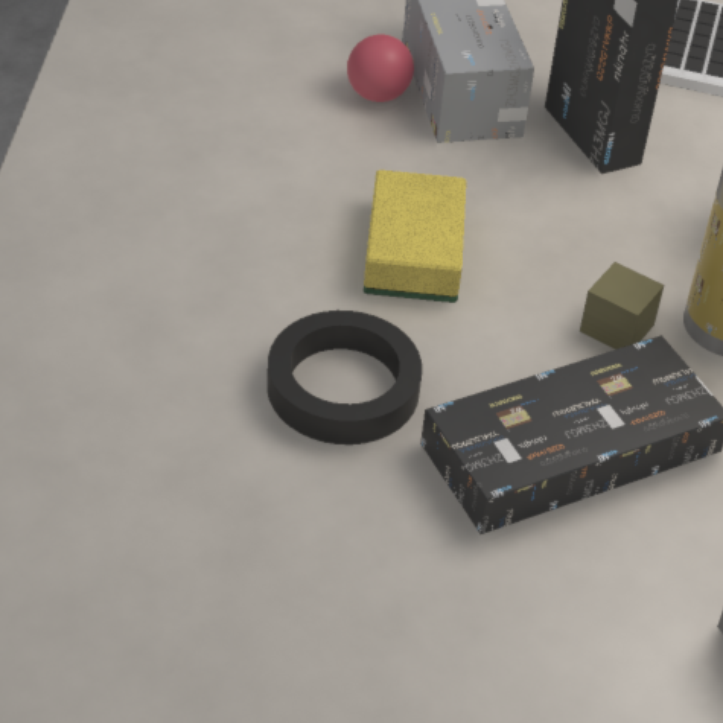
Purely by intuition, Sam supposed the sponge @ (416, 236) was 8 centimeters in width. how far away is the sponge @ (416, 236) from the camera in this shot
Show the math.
Real size ≈ 6.9 cm
Edges: (370, 231), (462, 240)
Size in the image = √((462 − 370)² + (240 − 231)²) = 92 px
Focal length ≈ 1660 px
Depth = focal length × real size / size in the image = 1660 × 6.9 / 92 = 124.5 cm
